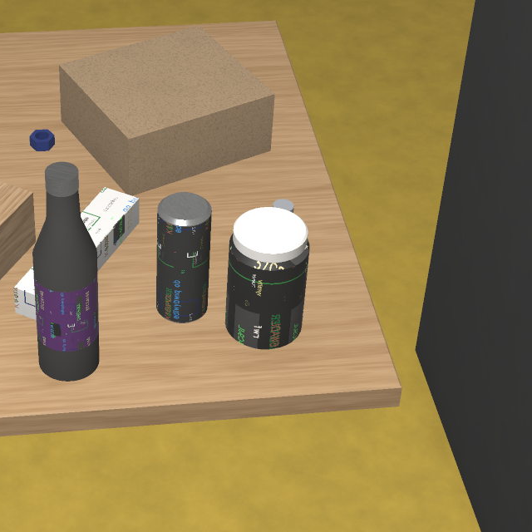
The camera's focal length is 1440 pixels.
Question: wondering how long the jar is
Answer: 0.14 meters

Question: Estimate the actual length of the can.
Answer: 0.14 meters

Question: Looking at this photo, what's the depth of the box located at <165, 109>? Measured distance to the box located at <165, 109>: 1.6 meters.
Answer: 1.6 meters

